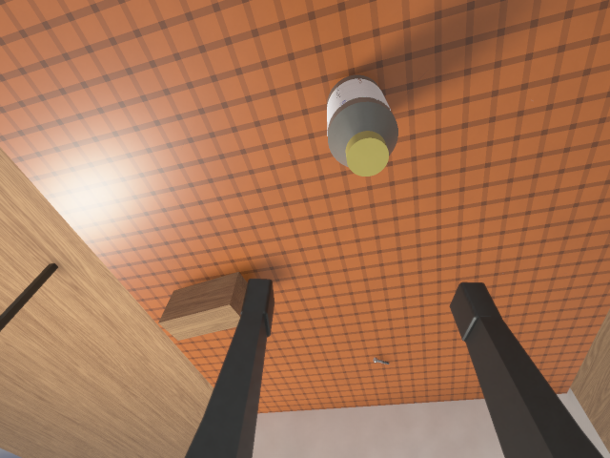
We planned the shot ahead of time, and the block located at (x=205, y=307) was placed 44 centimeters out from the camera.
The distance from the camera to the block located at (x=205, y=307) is 44 centimeters.
